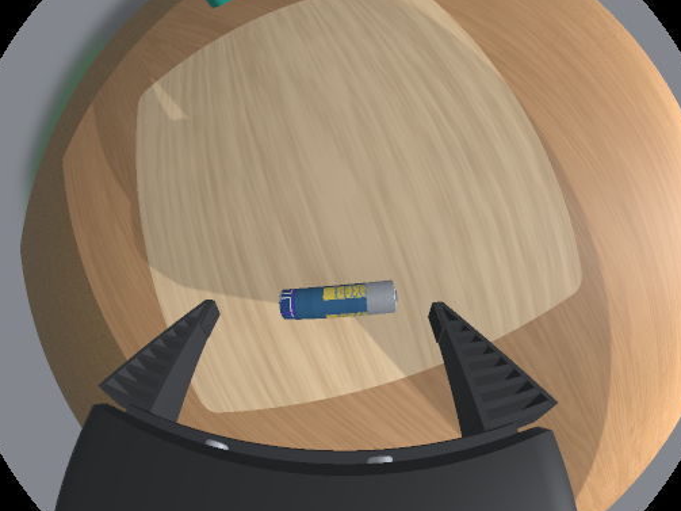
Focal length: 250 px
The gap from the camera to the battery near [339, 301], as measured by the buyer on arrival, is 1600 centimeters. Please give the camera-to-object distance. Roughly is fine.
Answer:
Roughly 10 centimeters. The 1600 centimeters figure must have the wrong number or unit.
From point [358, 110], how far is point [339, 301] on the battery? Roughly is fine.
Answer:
10 centimeters
